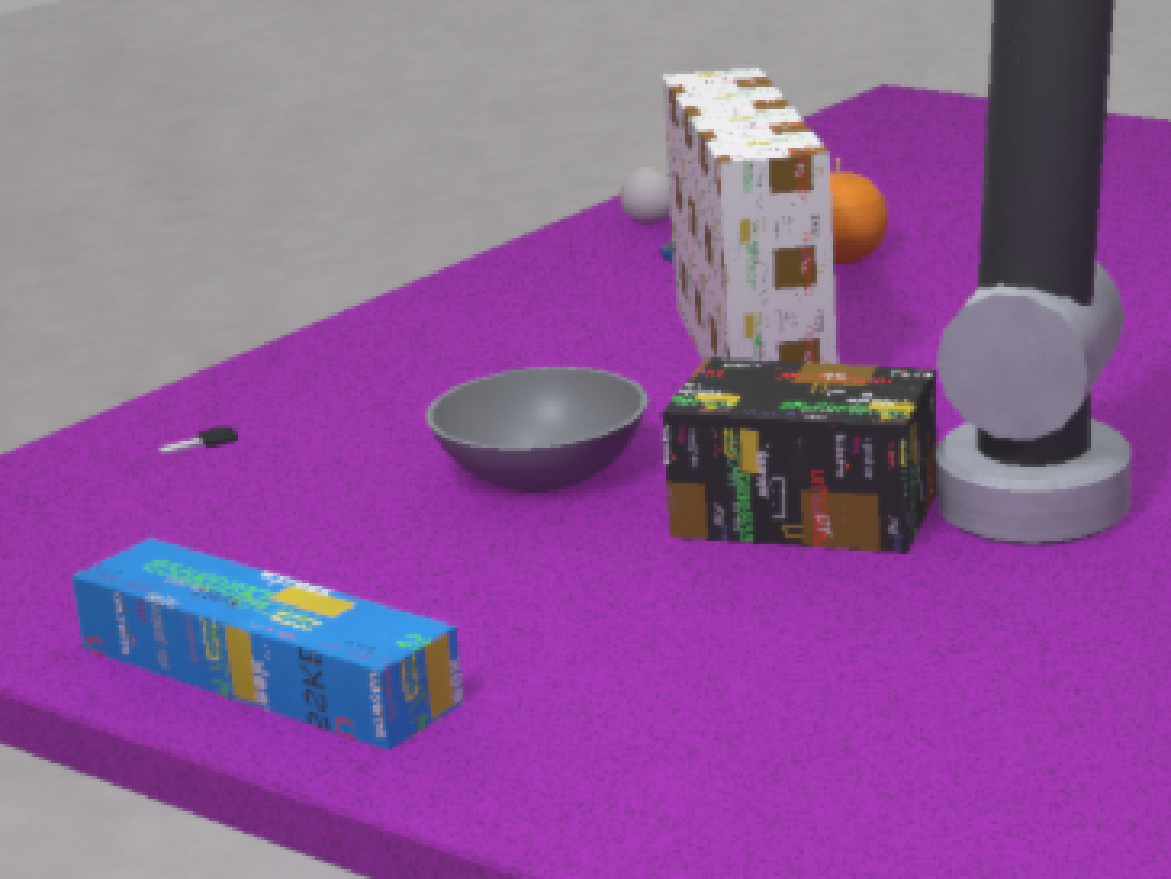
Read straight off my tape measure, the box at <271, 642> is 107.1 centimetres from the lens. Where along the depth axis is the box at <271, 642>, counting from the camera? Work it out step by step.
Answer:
Depth ≈ 107.1 cm (your figure)
Answer: 107.1 cm
